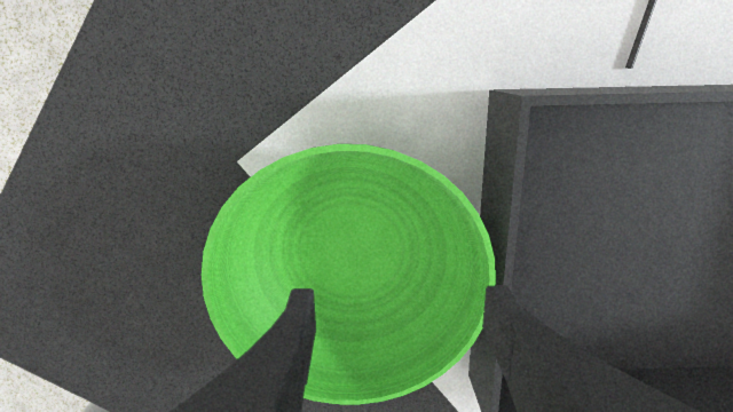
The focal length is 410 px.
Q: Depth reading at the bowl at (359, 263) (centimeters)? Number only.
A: 25.4
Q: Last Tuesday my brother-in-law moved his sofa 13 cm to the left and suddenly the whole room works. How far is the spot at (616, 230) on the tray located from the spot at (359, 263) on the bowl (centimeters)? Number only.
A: 15.7
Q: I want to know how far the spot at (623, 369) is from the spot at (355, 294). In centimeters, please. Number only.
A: 19.3
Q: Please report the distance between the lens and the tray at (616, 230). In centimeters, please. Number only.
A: 25
